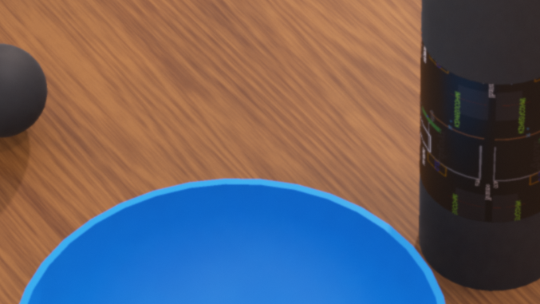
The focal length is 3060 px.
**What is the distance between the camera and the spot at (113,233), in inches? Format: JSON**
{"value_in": 47}

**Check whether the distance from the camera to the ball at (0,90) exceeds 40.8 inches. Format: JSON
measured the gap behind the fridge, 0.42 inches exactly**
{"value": true}

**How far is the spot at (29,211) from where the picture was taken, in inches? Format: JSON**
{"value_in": 50.2}

